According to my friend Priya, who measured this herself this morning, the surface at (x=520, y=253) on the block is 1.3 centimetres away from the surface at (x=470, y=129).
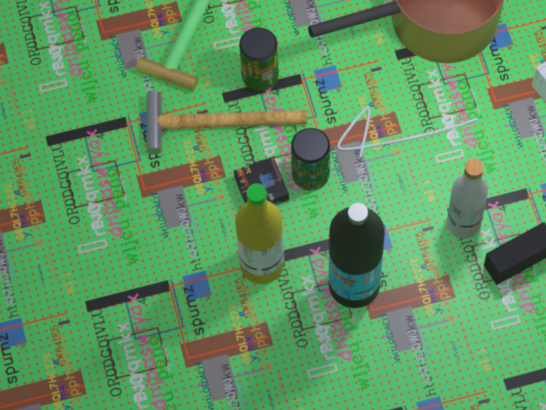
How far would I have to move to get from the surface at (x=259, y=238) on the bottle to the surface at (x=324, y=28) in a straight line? 43 centimetres
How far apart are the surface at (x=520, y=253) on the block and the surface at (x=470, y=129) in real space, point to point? 1.3 centimetres can't be right. It looks like about 27 centimetres.
